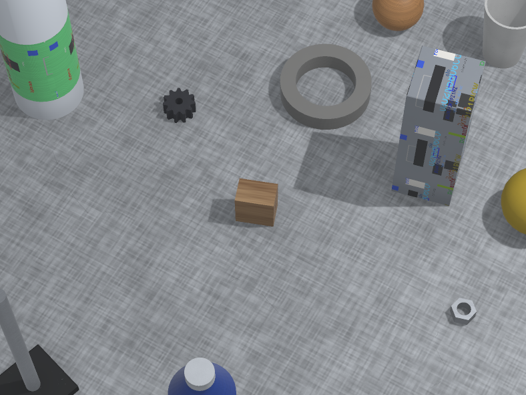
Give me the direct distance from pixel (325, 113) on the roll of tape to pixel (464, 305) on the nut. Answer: It's about 0.3 metres.
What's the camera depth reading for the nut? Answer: The camera is 1.54 metres from the nut.
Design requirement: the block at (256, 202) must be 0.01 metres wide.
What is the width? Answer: 0.05 metres wide.
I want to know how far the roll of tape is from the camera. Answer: That's 1.64 metres.
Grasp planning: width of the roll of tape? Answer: About 0.11 metres.
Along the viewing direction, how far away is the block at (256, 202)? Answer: About 1.55 metres from the camera.
